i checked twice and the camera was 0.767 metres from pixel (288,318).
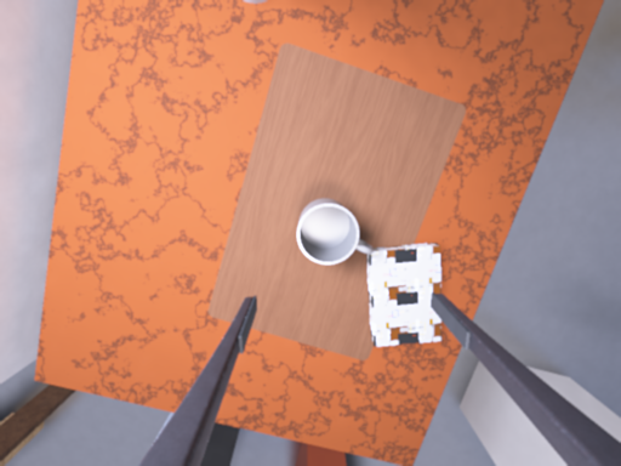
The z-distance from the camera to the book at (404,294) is 0.726 metres.
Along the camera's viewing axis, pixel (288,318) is 0.767 metres out.
